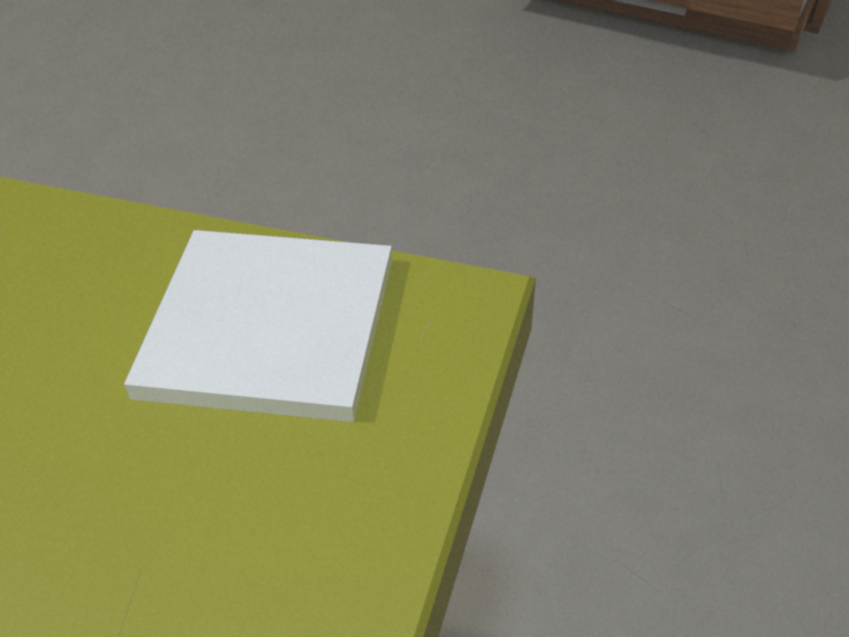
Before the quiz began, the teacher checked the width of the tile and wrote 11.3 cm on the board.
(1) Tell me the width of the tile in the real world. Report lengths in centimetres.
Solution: 11.3 cm
